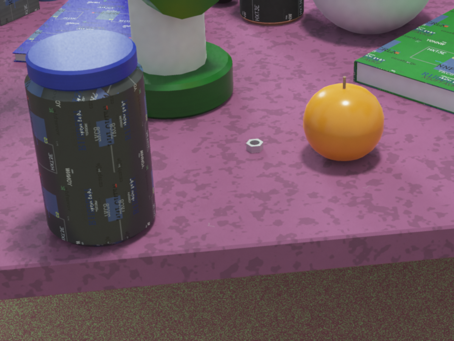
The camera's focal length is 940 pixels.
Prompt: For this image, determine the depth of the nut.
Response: Roughly 31.6 inches from the viewpoint.

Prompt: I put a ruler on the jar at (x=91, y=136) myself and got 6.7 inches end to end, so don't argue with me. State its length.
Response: From what you told me, 6.7 inches.

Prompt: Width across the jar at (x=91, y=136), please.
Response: 3.4 inches

